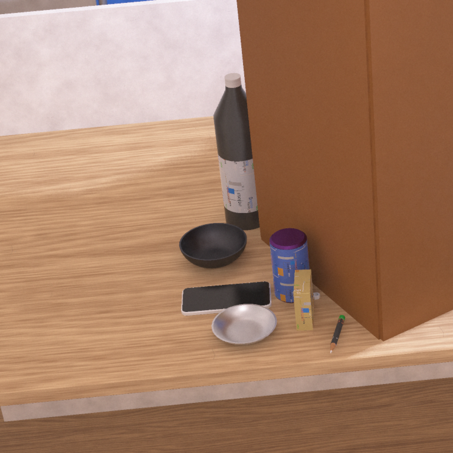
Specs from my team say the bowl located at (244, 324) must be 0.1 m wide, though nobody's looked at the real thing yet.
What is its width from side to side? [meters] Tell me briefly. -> The bowl located at (244, 324): about 0.11 m.
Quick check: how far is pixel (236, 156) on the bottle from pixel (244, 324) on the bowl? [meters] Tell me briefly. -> About 0.35 m apart.
